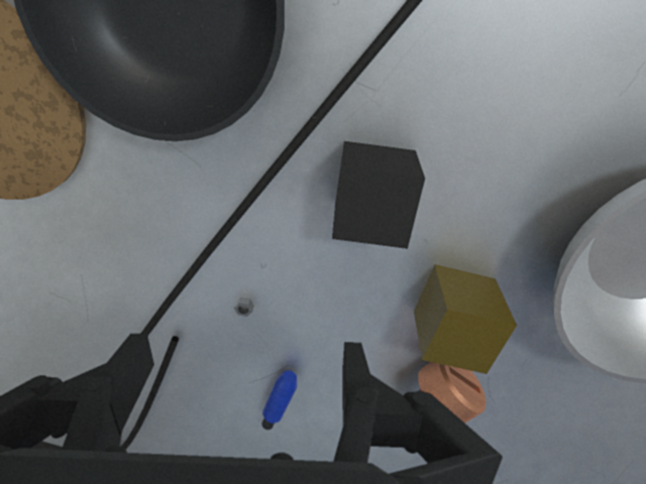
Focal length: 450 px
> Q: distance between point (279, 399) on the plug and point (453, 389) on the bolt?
Measured in 3D, the distance from point (279, 399) on the plug to point (453, 389) on the bolt is 109mm.
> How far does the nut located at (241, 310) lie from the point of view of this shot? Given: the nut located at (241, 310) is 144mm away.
The nut located at (241, 310) sits 144mm from the camera.
